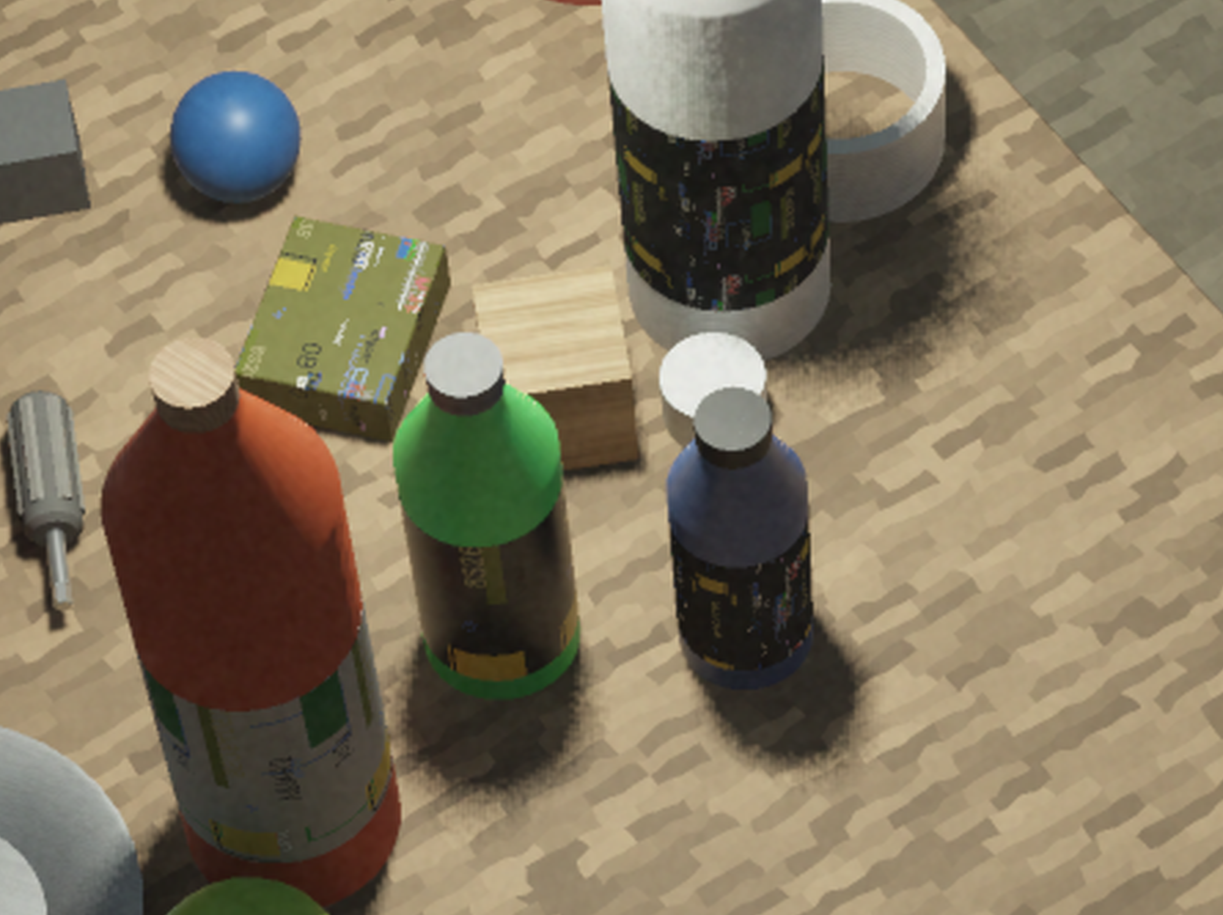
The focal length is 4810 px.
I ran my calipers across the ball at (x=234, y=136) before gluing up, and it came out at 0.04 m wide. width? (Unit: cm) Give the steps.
Actual span ~ 4.0 cm (given)
No estimate is needed, so the answer is 4.0 cm.
